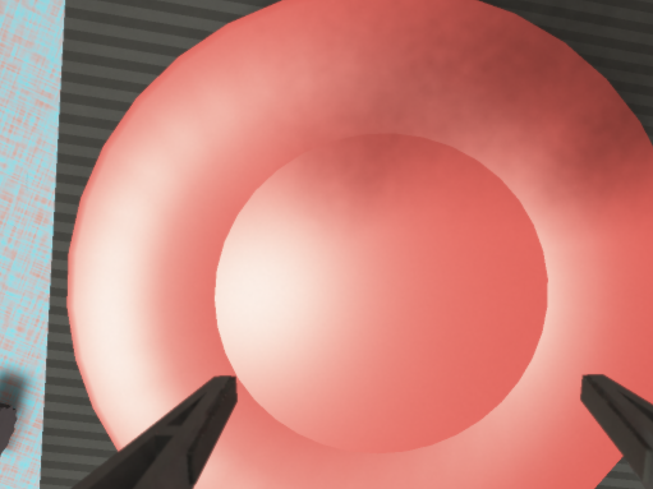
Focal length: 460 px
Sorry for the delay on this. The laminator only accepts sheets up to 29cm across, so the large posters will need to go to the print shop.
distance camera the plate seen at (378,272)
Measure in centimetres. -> 20.7 centimeters
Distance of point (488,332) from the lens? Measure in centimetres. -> 21.1 centimeters
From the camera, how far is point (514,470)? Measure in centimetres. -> 21.7 centimeters
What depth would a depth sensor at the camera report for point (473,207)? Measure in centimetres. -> 19.8 centimeters
